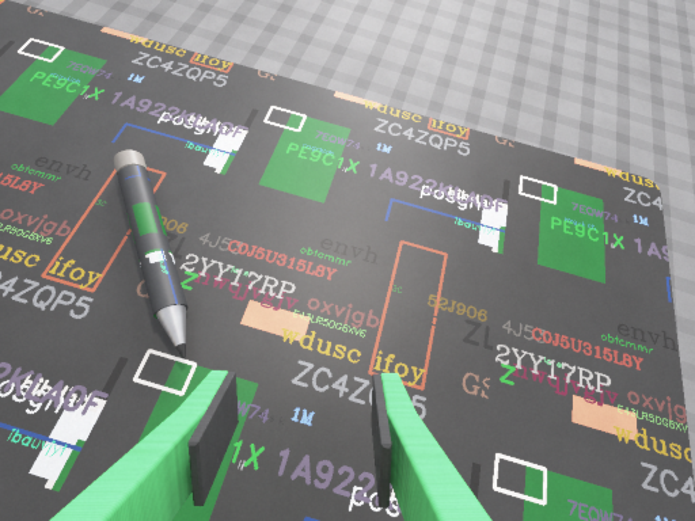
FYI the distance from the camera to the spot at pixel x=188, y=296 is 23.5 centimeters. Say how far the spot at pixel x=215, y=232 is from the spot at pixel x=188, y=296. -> 4.4 centimeters
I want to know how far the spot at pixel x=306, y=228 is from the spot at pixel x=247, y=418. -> 11.7 centimeters
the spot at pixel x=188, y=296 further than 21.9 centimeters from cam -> yes
